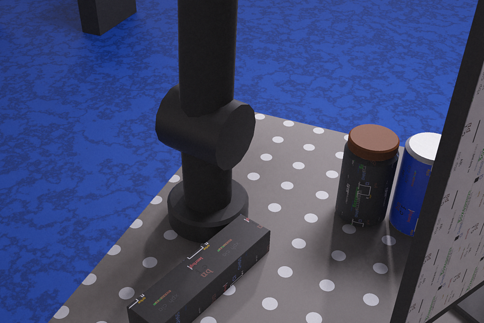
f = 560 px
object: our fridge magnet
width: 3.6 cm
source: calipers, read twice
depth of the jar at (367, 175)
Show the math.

Actual span ≈ 6.4 cm
Edge pixels: (340, 171), (393, 180)
Span in the image = √((393 − 340)² + (180 − 171)²) = 54 px
Distance from the camera = focal length × actual span / span in the image = 560 × 6.4 / 54 = 66.4 cm
